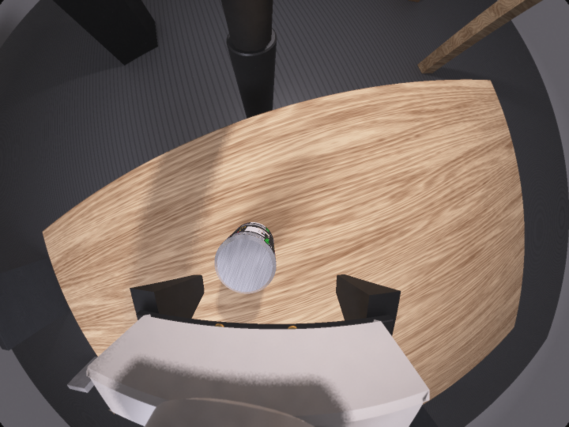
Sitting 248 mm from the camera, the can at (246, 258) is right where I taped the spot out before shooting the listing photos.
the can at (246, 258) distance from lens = 248 mm
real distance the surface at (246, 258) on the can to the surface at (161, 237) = 229 mm
